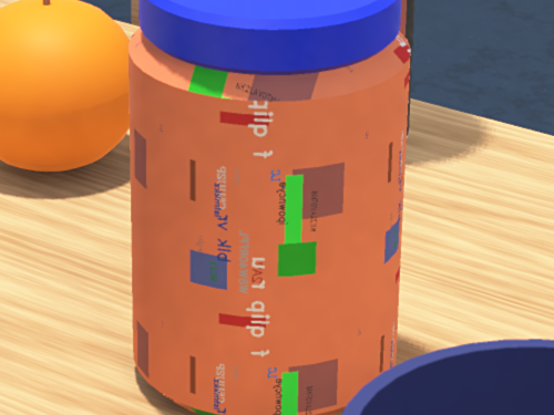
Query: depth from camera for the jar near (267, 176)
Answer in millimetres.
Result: 530 millimeters
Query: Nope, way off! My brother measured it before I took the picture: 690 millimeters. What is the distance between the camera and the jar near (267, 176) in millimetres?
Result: 690 millimeters
